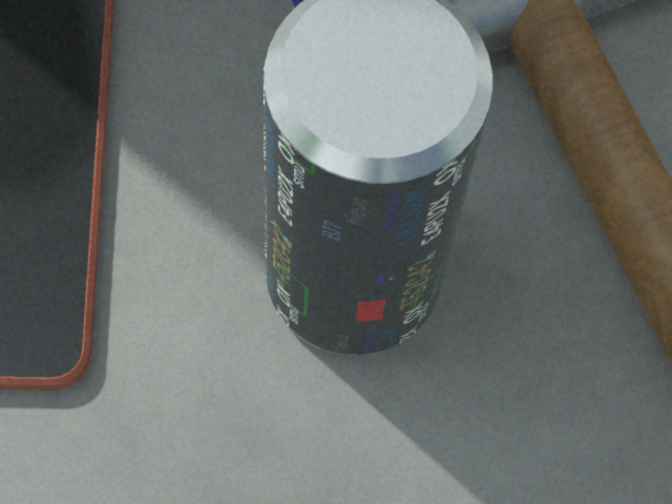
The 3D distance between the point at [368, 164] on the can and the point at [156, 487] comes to 15 cm.
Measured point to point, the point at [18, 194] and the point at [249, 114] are 8 cm apart.
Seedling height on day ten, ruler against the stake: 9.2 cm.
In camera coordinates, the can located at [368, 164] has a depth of 38 cm.
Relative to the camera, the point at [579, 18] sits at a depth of 52 cm.
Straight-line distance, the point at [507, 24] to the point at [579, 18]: 2 cm.
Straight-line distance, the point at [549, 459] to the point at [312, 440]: 7 cm.
